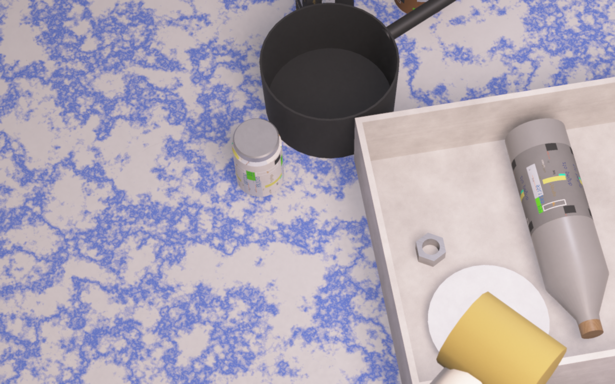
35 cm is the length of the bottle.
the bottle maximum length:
35 cm
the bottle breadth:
9 cm
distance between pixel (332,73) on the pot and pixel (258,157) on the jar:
28 cm
